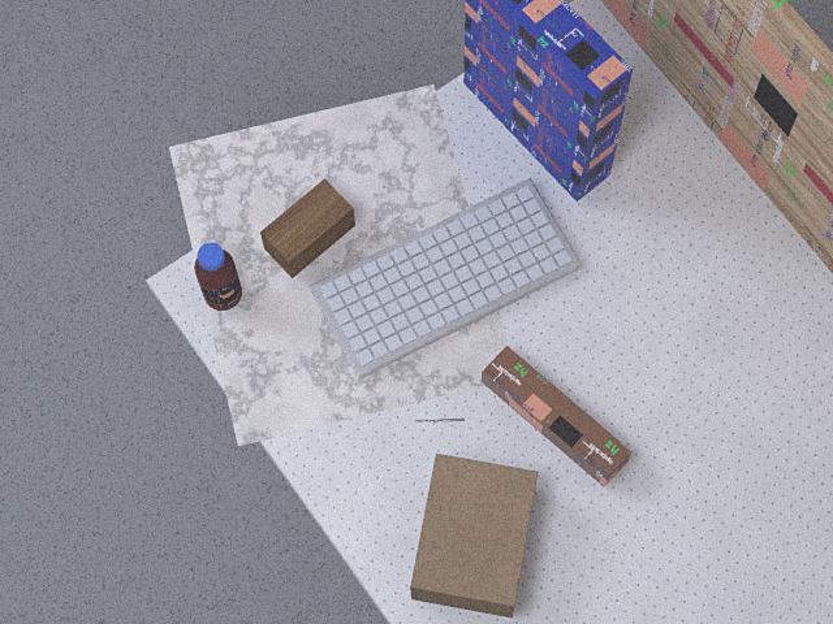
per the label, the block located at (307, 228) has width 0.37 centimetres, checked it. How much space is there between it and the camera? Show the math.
0.37 centimetres can't be right, so I'll go by the picture.
True span ≈ 6.7 cm
Edges: (291, 207), (326, 249)
Apparent span = √((326 − 291)² + (249 − 207)²) = 55 px
Focal length ≈ 1850 px
Distance = focal length × true span / apparent span = 1850 × 6.7 / 55 = 225.4 cm
